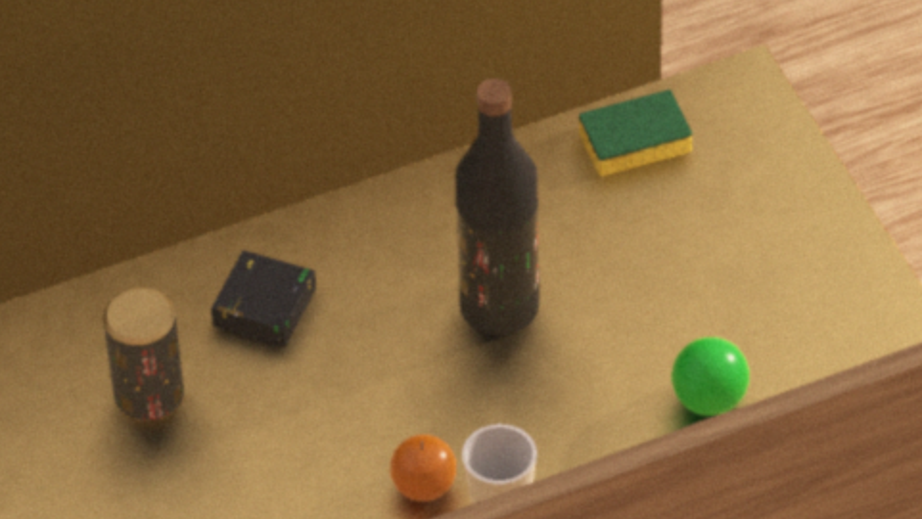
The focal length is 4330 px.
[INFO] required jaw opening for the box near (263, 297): 0.08m
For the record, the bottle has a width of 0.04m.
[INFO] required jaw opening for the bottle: 0.04m
